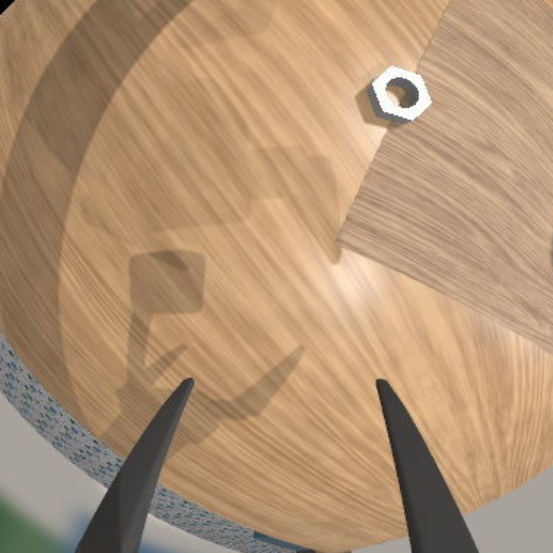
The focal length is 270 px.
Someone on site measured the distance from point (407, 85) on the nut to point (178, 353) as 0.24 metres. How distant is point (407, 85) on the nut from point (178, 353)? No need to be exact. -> 0.24 metres
